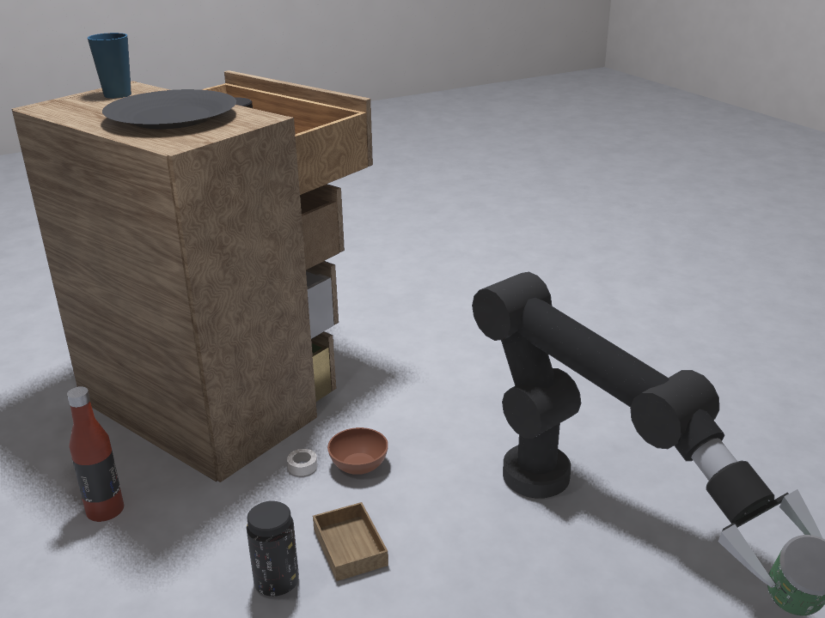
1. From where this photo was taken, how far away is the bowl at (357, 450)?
About 1.52m from the camera.
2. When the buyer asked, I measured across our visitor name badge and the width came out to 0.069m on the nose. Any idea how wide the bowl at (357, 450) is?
0.1m or so.
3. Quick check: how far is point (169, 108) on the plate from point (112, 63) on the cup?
Roughly 0.15m.
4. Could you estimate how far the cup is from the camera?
That's 1.43m.
